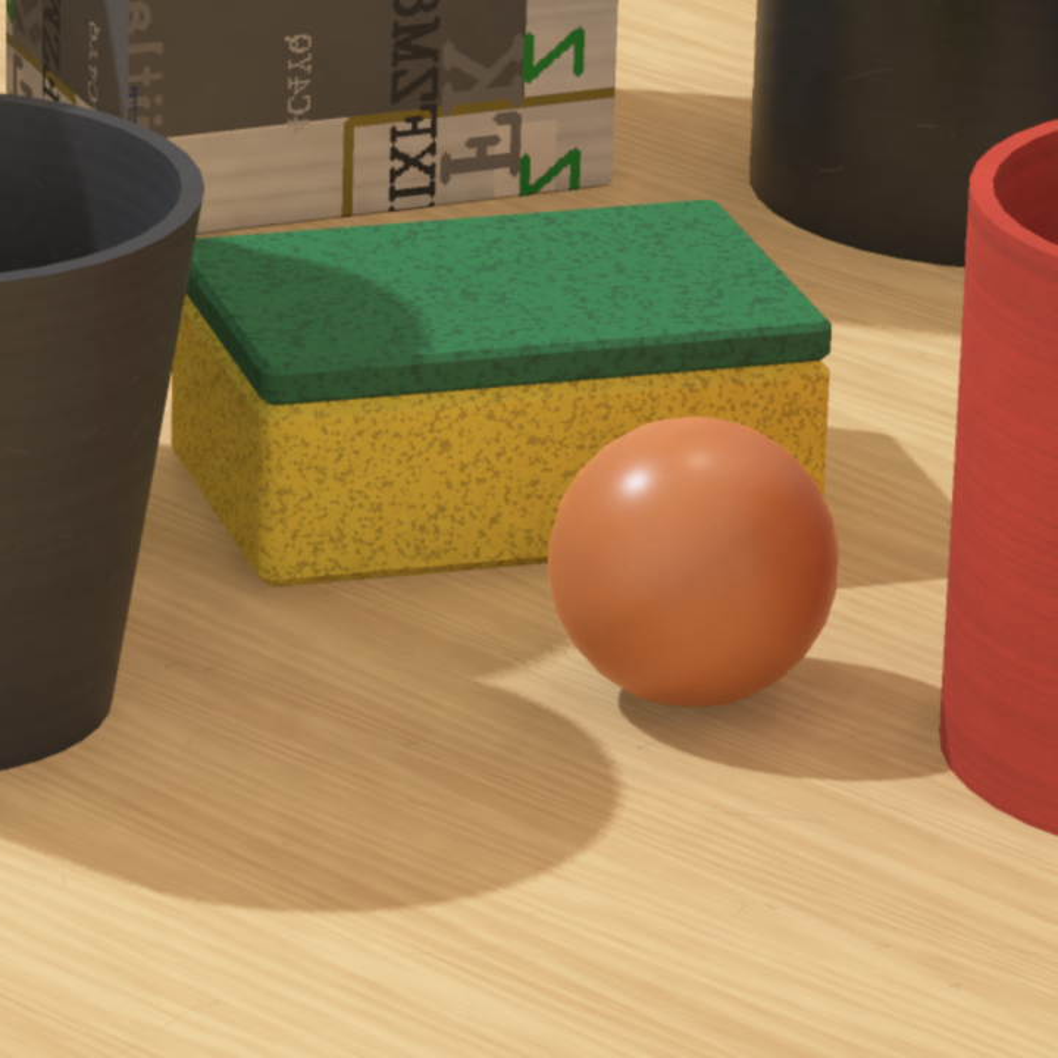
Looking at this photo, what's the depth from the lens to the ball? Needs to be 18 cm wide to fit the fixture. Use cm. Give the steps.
Actual size: about 3.9 cm
Edge pixels: (548, 562), (838, 562)
Apparent size = 838 - 548 = 290 px
Focal length: about 7210 px
Depth = focal length * actual size / apparent size = 7210 * 3.9 / 290 = 97.0 cm
